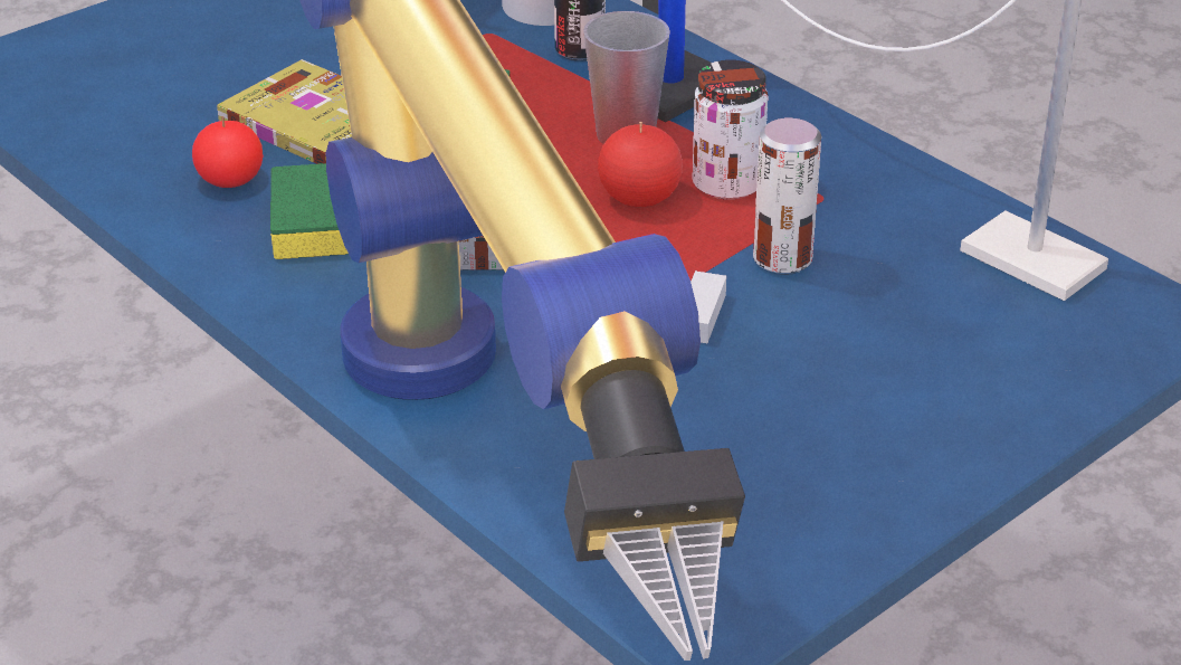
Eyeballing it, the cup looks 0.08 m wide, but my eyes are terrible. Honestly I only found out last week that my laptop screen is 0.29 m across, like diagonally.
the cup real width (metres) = 0.07
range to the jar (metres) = 1.79
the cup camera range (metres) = 1.84
